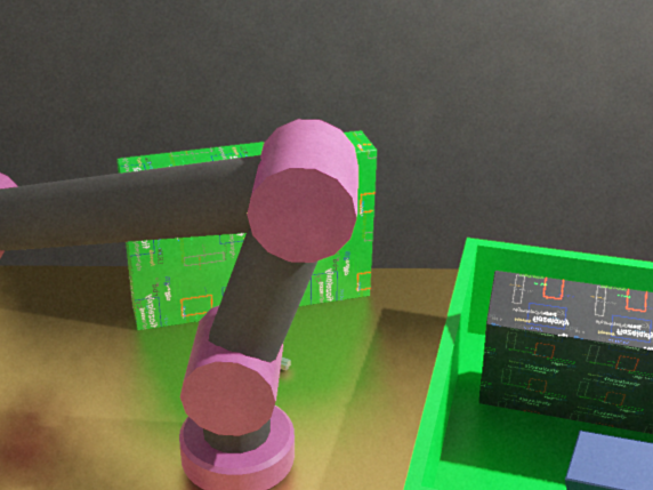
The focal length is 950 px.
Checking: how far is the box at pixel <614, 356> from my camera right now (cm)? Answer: 85.5
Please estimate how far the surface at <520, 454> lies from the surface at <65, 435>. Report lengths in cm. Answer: 45
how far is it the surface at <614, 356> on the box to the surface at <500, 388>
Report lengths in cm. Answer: 13.7
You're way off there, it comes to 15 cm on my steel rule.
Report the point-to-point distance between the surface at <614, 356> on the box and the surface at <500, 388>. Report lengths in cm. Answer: 15
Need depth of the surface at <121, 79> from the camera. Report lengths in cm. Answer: 152.4
